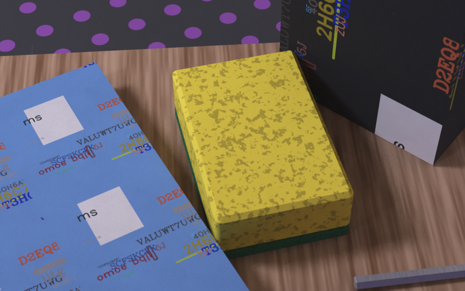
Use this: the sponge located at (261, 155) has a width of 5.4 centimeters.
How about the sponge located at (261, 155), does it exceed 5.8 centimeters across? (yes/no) no
